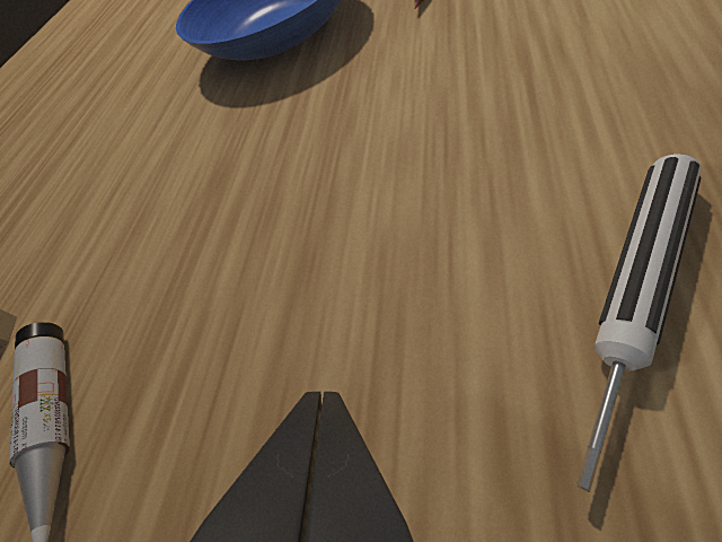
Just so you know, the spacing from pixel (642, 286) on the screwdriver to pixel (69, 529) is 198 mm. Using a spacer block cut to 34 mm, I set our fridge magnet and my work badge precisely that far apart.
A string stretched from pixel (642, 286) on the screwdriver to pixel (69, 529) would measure 198 mm.
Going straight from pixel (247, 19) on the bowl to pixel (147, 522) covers 338 mm.
